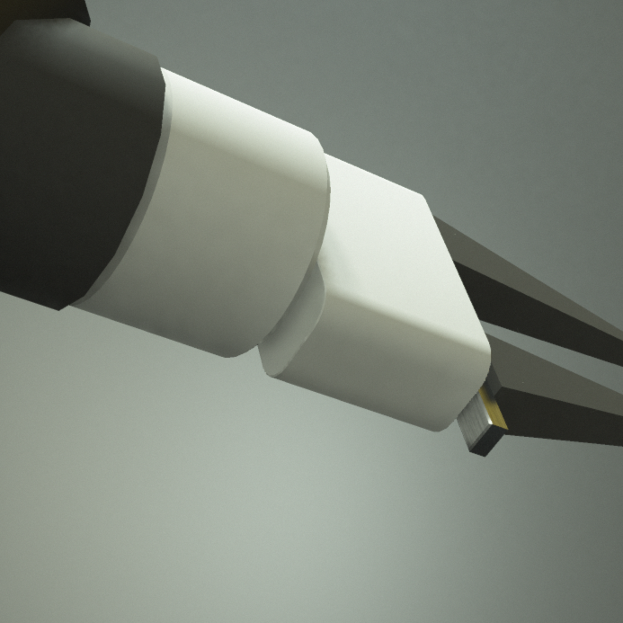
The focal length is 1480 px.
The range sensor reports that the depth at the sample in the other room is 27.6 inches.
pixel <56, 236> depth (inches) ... 12.9
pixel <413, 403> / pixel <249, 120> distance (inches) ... 3.2
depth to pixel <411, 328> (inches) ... 14.2
